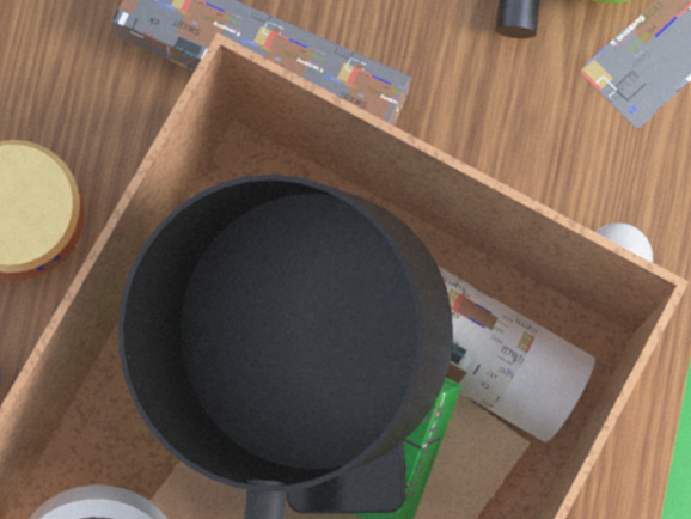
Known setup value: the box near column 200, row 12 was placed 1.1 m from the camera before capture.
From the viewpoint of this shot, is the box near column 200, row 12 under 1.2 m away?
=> yep
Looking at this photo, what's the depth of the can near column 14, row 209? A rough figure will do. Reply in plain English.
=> 1.1 m from the camera.
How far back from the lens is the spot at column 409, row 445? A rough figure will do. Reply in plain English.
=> It's 1 m away.
